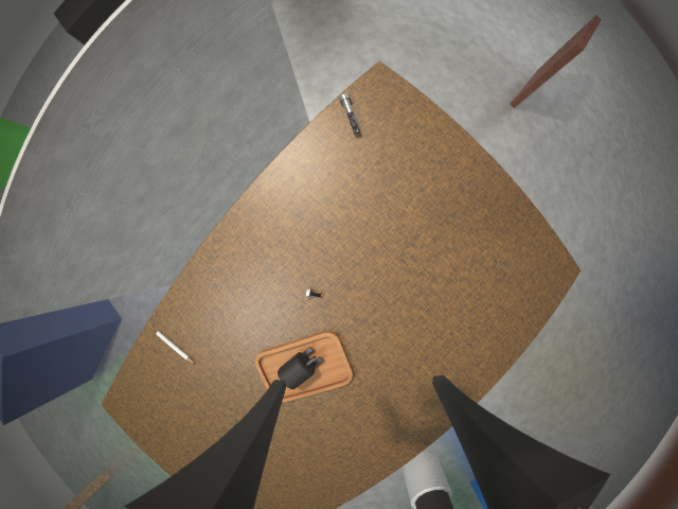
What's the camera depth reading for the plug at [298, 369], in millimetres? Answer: Looks like 387 mm.
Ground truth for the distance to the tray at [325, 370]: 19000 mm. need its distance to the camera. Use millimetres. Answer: I think there's been a mix-up: it looks like 429 mm, not 19000 mm.
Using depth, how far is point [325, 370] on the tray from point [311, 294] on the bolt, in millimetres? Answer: That's roughly 129 mm.
